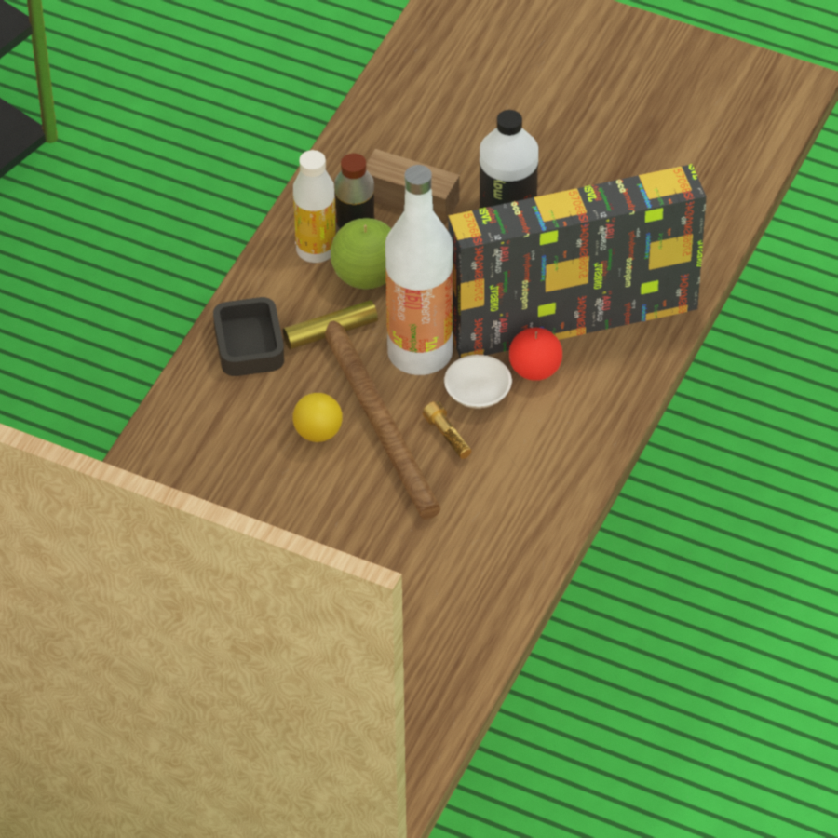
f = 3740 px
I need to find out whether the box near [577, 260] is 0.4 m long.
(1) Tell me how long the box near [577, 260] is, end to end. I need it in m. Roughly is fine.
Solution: It's 0.3 m long.
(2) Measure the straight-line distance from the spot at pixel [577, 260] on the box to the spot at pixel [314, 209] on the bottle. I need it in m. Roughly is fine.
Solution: About 0.3 m.
